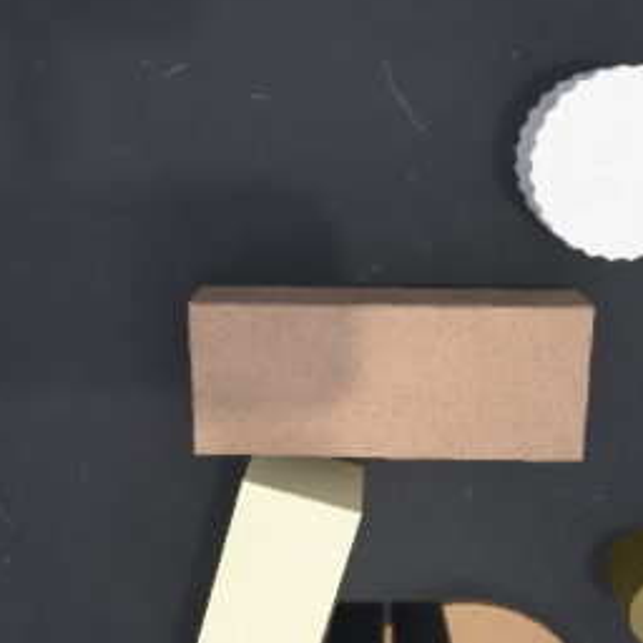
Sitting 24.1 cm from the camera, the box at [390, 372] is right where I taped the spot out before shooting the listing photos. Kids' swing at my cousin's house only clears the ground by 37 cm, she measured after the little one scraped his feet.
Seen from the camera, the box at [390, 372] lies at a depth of 24.1 cm.
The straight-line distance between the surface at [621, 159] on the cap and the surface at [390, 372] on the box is 8.2 cm.
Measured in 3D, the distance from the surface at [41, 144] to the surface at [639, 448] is 19.8 cm.
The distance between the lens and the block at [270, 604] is 25.1 cm.
